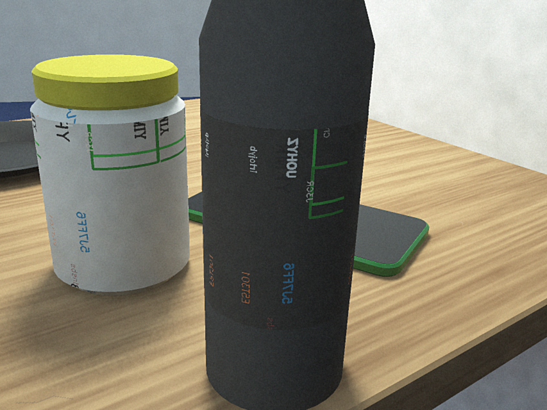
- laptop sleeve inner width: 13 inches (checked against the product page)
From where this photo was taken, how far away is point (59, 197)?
Its depth is about 10.6 inches.

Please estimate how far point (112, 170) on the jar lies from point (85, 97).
Somewhere around 1.4 inches.

